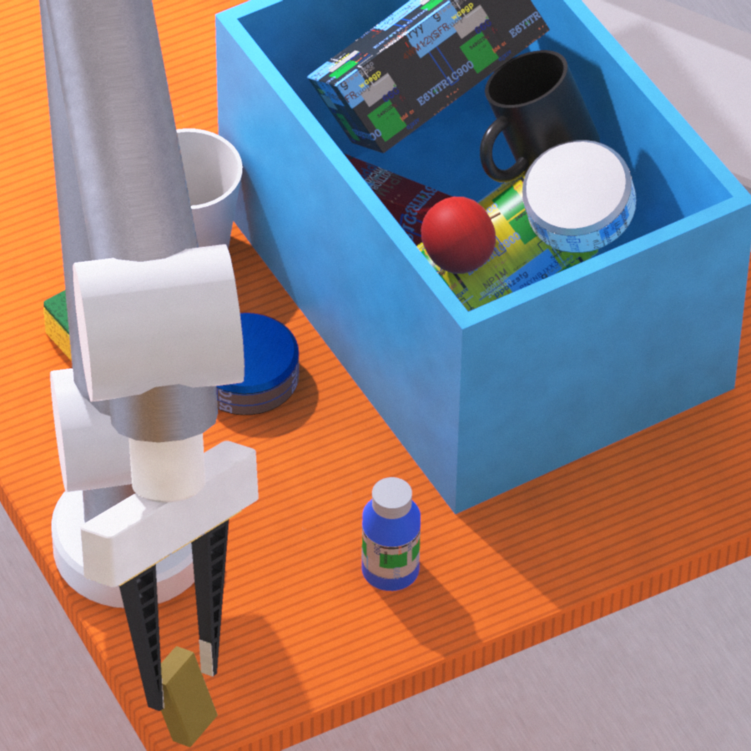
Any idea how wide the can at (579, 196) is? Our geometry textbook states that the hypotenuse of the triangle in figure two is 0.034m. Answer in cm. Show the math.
Depth ≈ 325.6 cm
Endpoints: (526, 211), (632, 181)
Span in pixels = √((632 - 526)² + (211 - 181)²) = 110 px
Focal length ≈ 4240 px
Physical span = depth · span in pixels / focal length = 325.6 · 110 / 4240 = 8.4 cm
